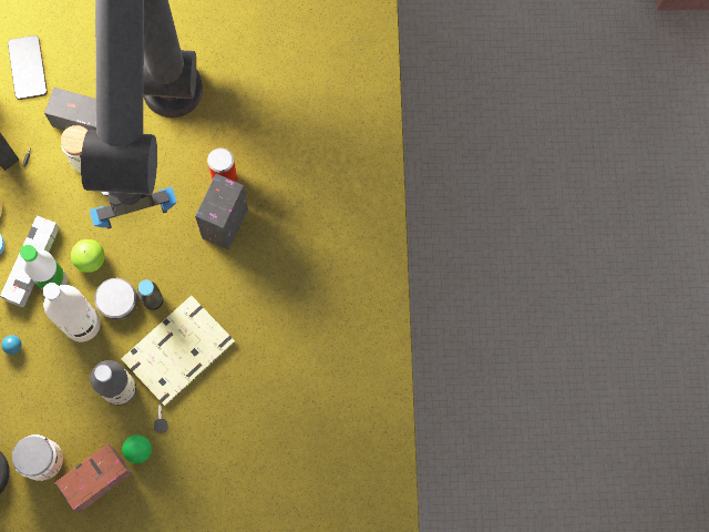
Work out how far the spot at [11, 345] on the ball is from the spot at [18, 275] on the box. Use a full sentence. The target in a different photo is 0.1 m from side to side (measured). Going straight from the spot at [11, 345] on the ball to the spot at [18, 275] on the box covers 0.15 m.
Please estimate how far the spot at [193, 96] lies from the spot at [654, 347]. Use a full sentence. As the crow flies, the spot at [193, 96] to the spot at [654, 347] is 1.58 m.
